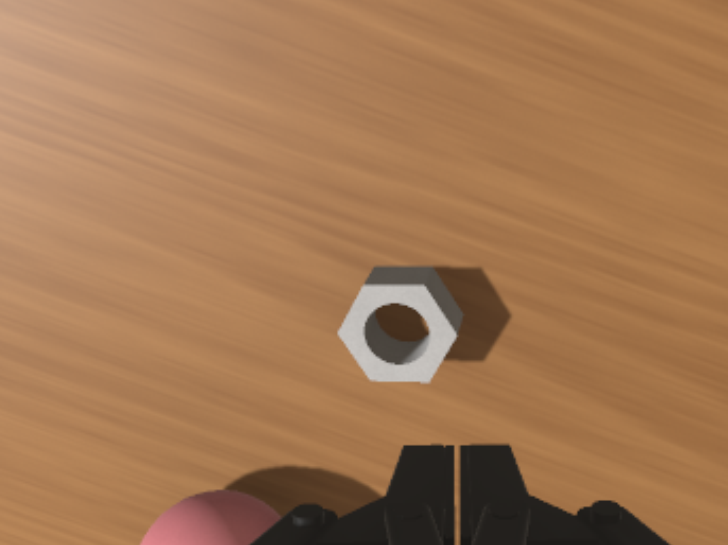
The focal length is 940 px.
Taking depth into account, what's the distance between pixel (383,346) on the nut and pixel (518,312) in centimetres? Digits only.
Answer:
3.5
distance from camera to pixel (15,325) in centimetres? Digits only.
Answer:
26.7
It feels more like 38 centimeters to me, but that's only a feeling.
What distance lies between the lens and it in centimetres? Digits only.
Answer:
26.7
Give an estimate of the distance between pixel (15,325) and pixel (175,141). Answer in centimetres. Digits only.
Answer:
7.3
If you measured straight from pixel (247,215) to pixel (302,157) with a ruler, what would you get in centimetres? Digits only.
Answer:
2.1
